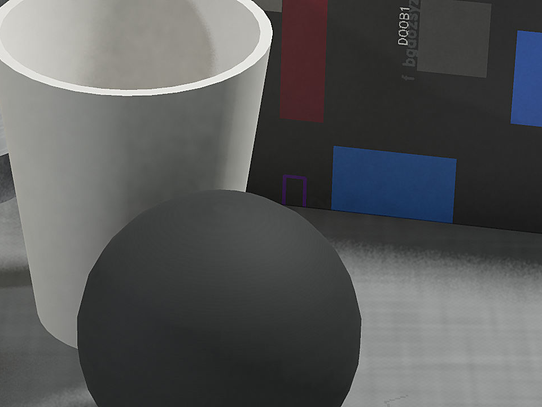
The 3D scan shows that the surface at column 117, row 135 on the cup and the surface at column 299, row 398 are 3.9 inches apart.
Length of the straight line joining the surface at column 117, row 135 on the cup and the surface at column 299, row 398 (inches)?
3.9 inches.
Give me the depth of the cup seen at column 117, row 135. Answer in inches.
30.5 inches.
